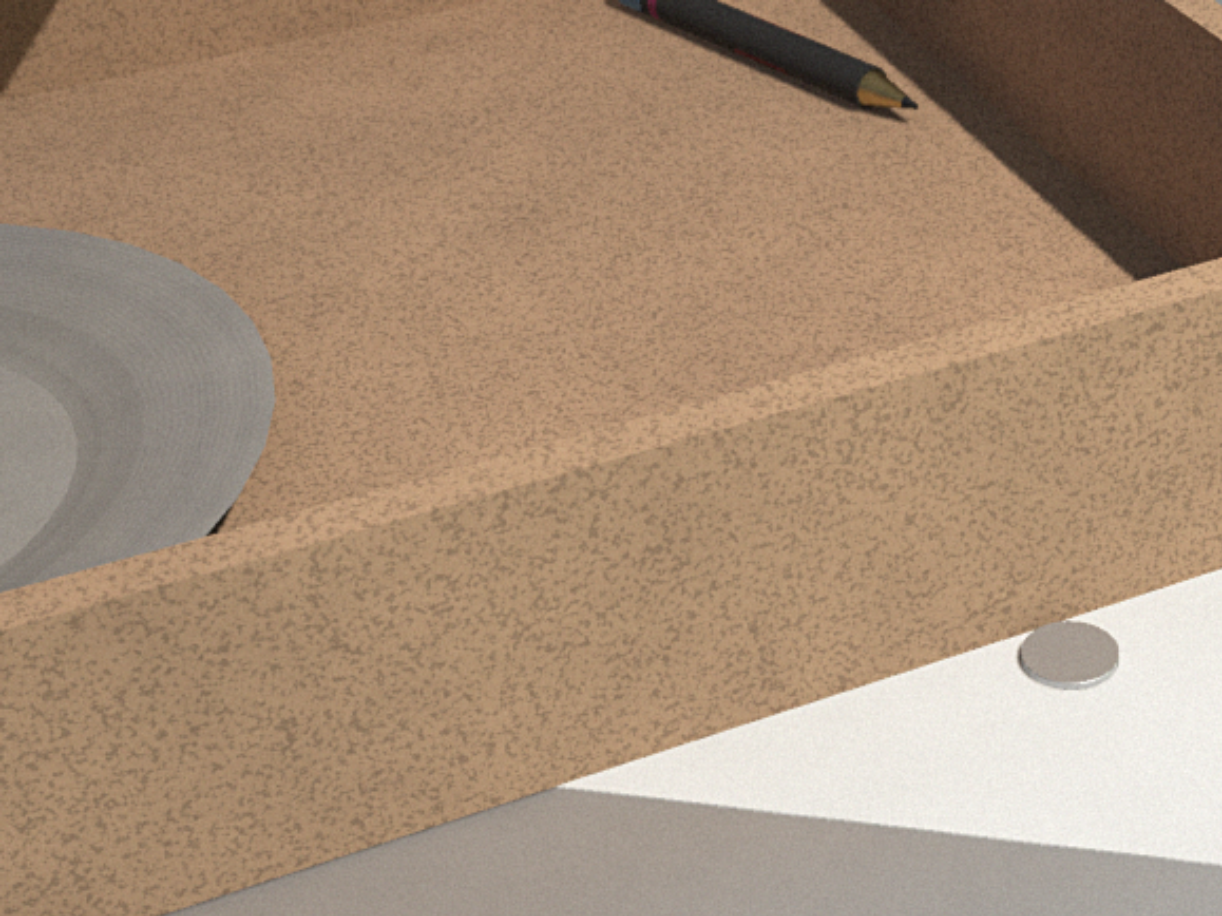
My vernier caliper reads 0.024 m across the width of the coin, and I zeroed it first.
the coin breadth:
0.024 m
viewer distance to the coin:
0.565 m
